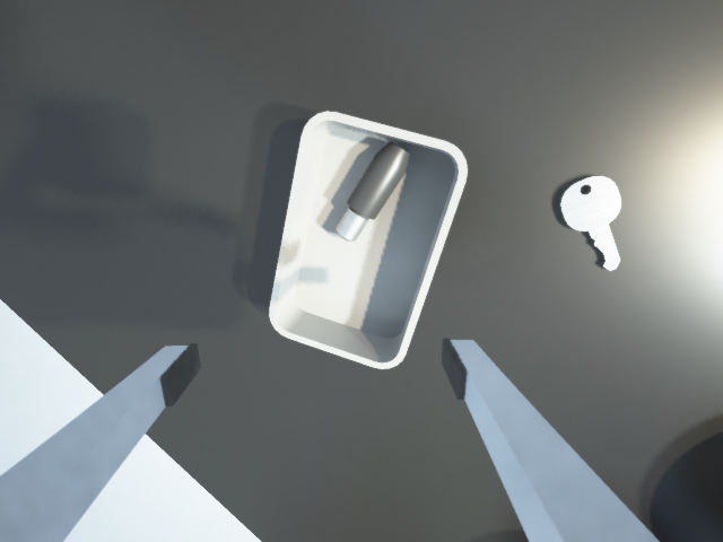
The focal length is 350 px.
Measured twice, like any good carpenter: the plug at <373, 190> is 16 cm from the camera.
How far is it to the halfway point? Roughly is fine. 8 cm
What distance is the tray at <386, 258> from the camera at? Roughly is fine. About 18 cm
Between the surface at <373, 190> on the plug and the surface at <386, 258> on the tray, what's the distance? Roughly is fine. About 4 cm
